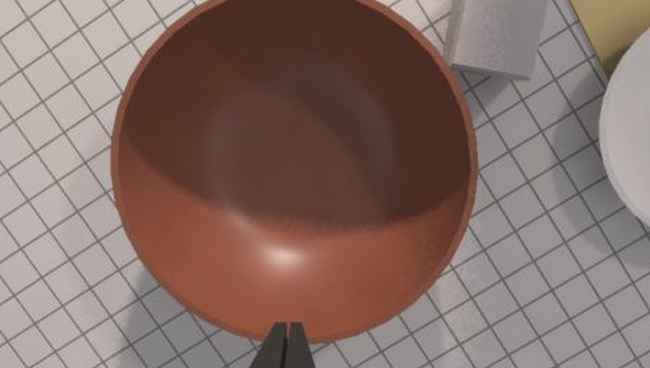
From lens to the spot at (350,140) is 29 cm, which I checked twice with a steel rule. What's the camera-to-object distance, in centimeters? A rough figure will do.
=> It's 29 cm away.
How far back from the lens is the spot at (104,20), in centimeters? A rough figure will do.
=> 29 cm.
